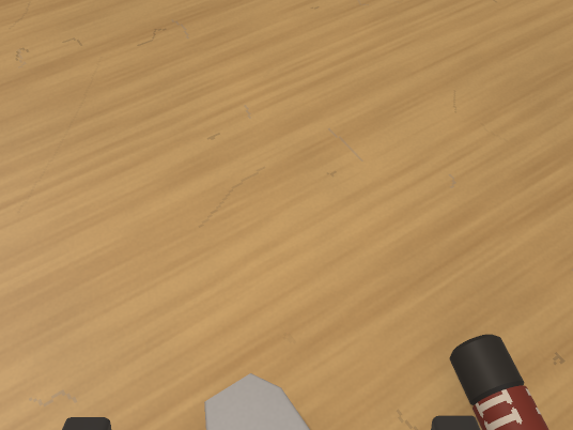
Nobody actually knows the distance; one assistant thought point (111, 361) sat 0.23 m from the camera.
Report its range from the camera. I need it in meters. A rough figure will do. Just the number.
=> 0.13
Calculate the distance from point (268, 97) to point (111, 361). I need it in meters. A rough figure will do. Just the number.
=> 0.09
